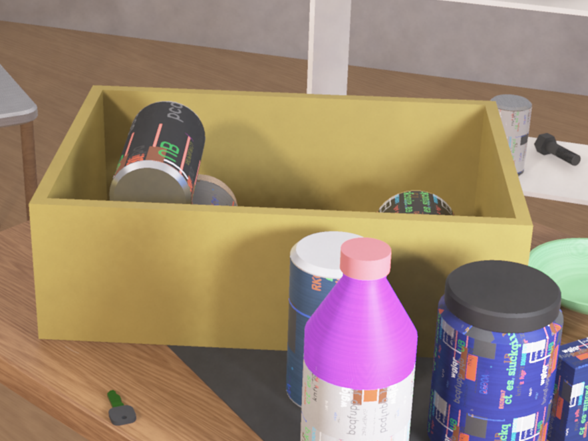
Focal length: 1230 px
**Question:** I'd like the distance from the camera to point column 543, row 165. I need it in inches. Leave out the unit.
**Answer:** 80

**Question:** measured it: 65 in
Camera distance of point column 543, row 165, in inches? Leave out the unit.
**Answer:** 65

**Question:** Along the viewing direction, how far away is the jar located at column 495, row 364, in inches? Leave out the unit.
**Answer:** 26

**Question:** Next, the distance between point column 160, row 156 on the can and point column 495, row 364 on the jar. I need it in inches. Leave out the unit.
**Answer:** 10

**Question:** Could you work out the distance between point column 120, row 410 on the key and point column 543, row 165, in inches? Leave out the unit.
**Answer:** 41

